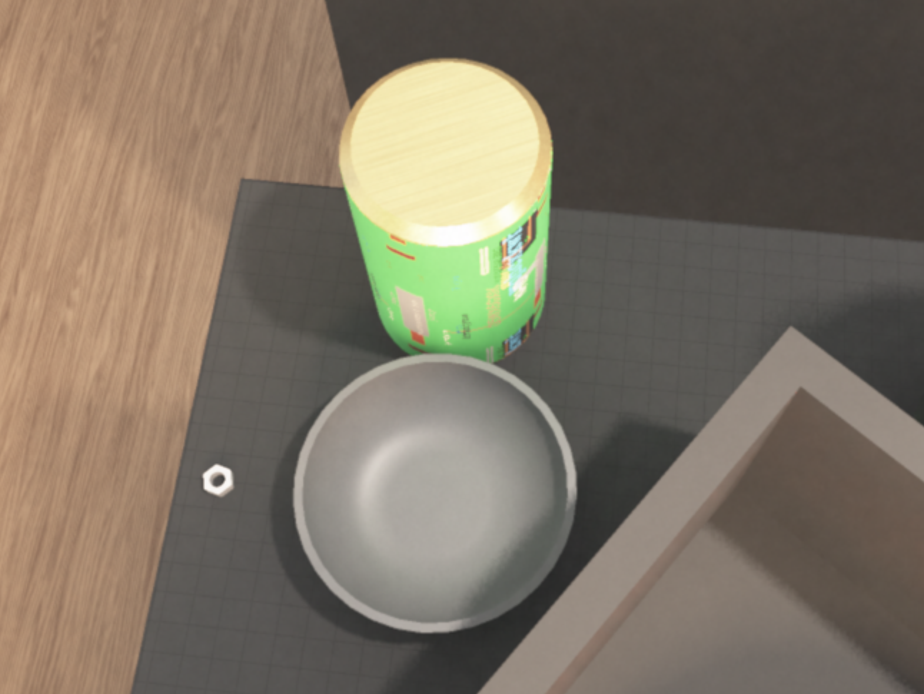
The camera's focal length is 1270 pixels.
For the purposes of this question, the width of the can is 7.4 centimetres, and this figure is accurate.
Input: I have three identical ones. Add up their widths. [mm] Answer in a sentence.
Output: Going by the figure you gave, it's 222 mm.
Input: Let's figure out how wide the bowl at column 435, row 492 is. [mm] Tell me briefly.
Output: 113 mm wide.
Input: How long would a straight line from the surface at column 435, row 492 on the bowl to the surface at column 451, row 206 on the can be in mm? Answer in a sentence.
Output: I get 154 mm.
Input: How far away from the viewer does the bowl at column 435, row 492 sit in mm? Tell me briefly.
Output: 544 mm.
